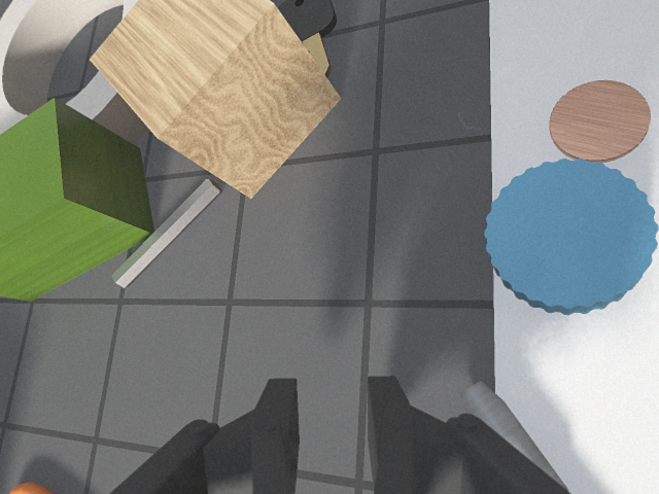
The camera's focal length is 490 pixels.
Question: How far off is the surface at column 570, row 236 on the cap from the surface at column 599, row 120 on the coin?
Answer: Approximately 1.6 in

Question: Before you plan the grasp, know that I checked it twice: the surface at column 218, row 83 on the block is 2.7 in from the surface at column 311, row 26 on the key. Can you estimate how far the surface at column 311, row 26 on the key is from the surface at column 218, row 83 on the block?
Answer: 2.7 in

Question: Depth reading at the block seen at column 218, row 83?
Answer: Approximately 5.7 in

